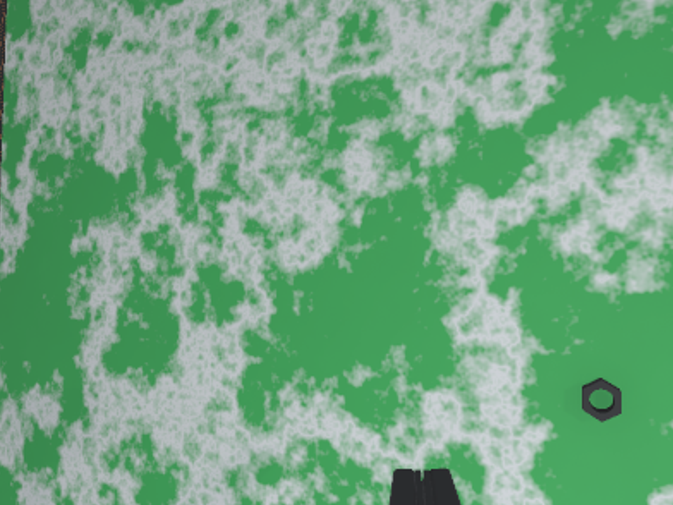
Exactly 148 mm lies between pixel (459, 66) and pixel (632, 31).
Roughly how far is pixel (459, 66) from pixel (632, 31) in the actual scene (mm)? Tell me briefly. The segment joining pixel (459, 66) and pixel (632, 31) has a length of 148 mm.
